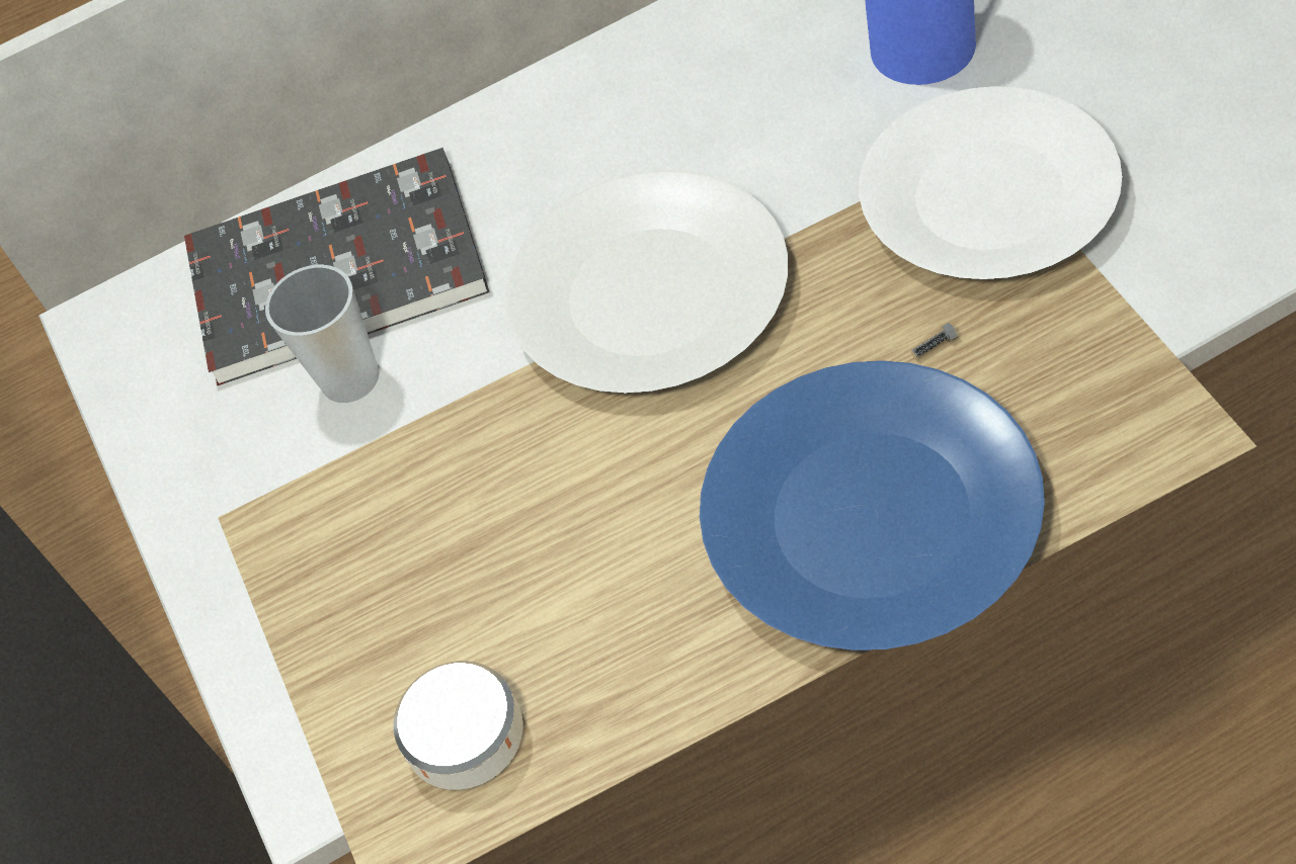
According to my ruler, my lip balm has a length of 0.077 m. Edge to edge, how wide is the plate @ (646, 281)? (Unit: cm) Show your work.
Distance from the camera ≈ 143.4 cm
Edge pixels: (510, 326), (782, 236)
Apparent size = √((782 − 510)² + (326 − 236)²) = 287 px
Focal length ≈ 1800 px
Actual size = distance from the camera × apparent size ÷ focal length = 143.4 × 287 ÷ 1800 = 22.9 cm
